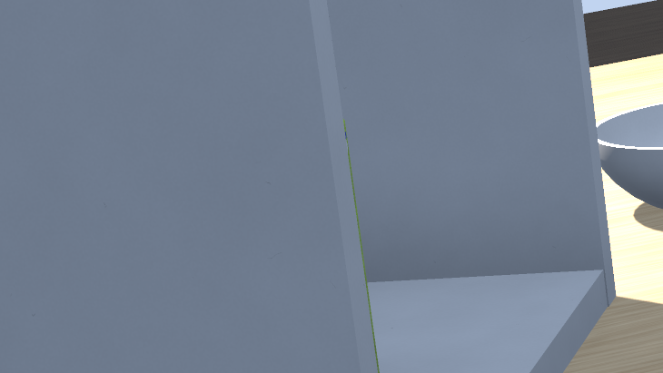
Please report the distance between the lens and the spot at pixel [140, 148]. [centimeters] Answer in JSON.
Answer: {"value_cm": 64.3}
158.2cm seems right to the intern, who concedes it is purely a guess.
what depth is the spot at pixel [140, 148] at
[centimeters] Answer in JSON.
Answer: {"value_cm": 64.3}
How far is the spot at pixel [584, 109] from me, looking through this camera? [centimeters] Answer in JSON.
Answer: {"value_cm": 89.9}
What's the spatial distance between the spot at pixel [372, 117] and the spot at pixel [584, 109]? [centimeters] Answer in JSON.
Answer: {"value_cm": 7.6}
